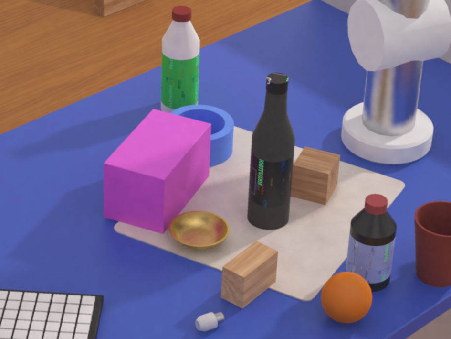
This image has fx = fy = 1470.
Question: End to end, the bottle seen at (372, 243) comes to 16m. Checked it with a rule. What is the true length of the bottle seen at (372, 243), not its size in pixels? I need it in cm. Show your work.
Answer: 16m can't be right, so I'll go by the picture.
Depth ≈ 195.8 cm
Endpoints: (367, 281), (377, 193)
Size in pixels = √((377 - 367)² + (281 - 193)²) = 89 px
Actual size = depth · size in pixels / focal length = 195.8 · 89 / 1470 = 11.9 cm
